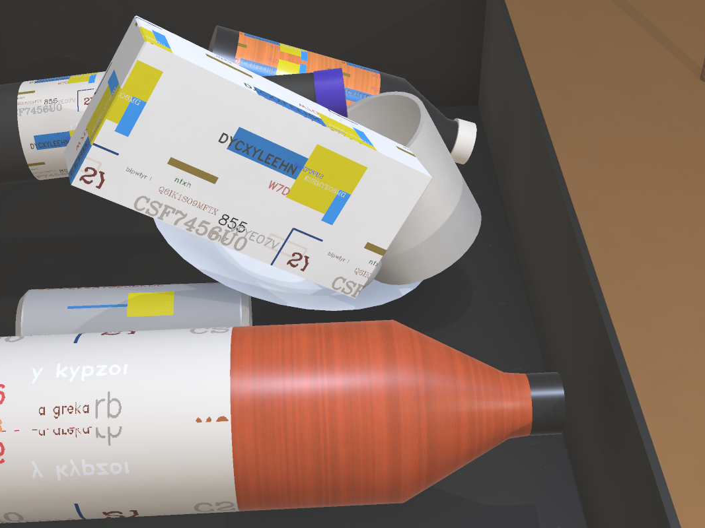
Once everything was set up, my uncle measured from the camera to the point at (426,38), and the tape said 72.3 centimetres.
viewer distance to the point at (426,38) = 72.3 centimetres
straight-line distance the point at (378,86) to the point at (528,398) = 24 centimetres
